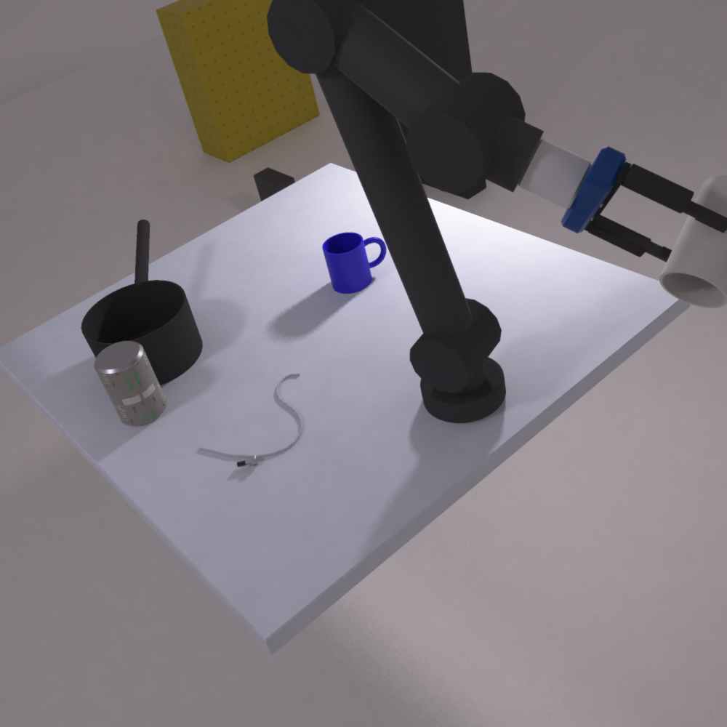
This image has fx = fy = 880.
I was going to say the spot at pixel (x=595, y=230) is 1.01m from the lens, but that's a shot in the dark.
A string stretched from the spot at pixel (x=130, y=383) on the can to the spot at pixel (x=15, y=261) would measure 2.75m.
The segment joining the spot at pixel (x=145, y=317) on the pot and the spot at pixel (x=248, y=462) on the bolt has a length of 0.42m.
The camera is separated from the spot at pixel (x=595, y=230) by 0.93m.
